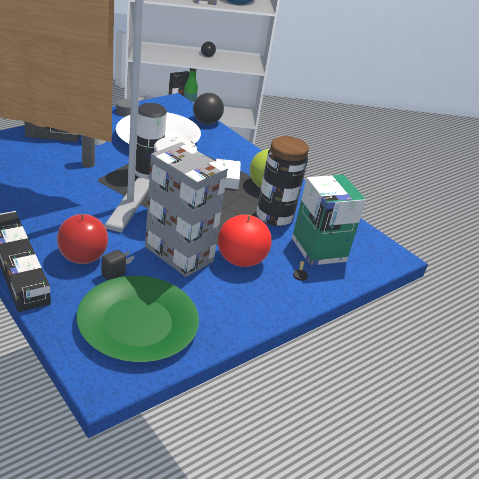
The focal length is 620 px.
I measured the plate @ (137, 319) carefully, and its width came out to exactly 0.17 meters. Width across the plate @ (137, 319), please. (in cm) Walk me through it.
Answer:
Physical size = 17.0 cm, as given
There's nothing to calculate: the width is 17.0 cm.
